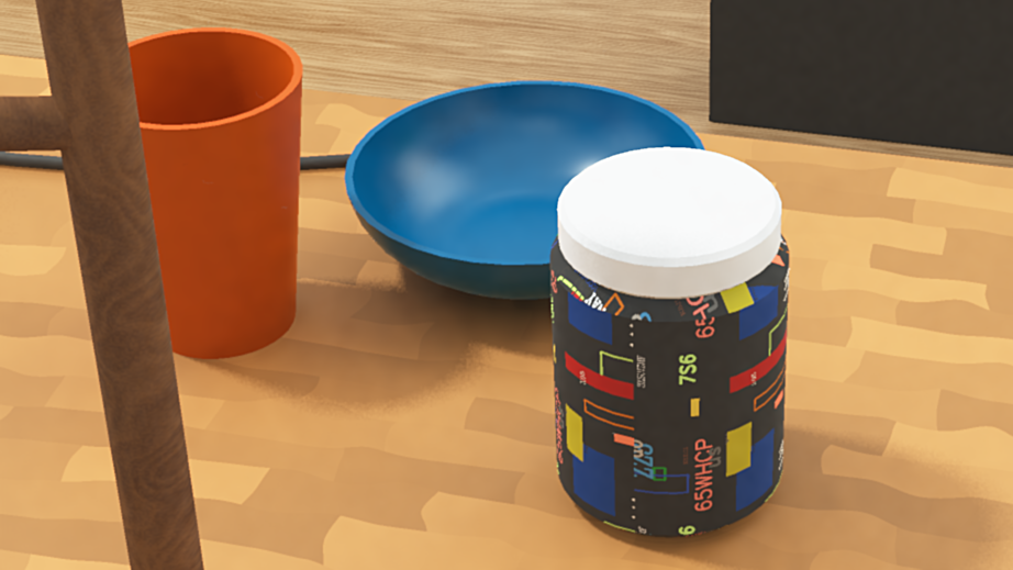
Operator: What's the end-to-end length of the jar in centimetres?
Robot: ~13 centimeters.
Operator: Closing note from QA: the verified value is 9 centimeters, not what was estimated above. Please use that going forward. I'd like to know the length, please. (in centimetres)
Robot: 9 centimeters.
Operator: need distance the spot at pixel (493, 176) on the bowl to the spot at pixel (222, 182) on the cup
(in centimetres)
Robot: ~12 centimeters.
